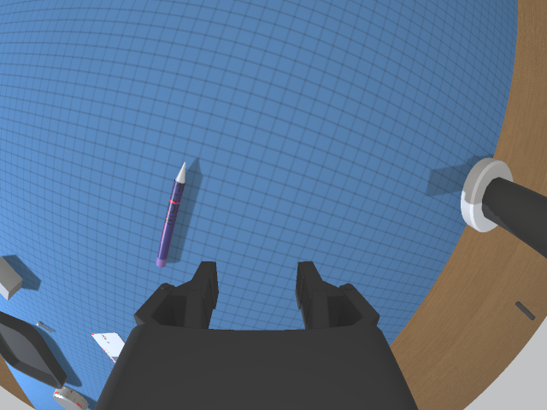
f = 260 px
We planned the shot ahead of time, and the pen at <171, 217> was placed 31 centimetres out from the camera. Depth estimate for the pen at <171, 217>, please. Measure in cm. 31 centimetres
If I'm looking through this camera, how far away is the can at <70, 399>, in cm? 44.4 centimetres
